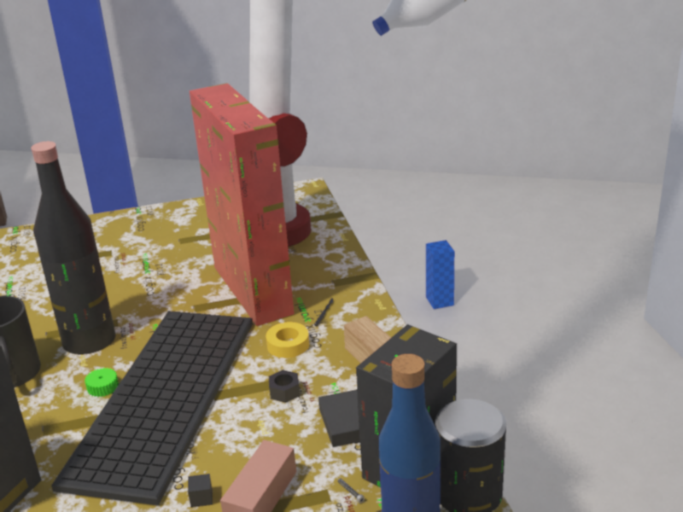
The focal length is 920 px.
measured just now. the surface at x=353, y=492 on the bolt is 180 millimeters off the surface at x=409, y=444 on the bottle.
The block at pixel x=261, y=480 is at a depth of 1002 millimeters.
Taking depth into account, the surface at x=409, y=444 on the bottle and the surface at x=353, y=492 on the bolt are 180 millimeters apart.
